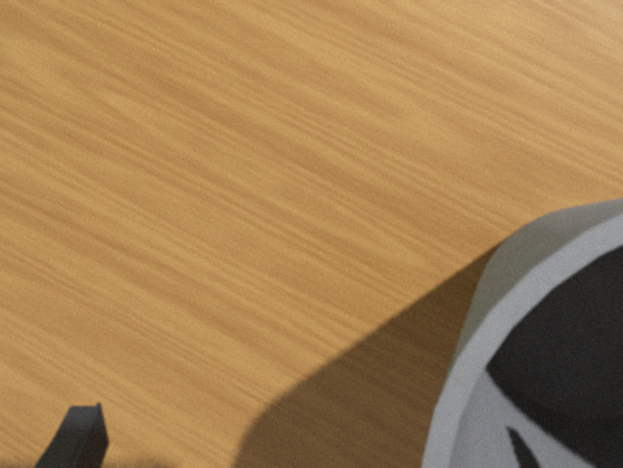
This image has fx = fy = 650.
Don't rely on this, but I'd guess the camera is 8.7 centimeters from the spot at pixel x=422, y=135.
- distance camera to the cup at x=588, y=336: 15.4 centimeters
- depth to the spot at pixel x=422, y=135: 15.8 centimeters
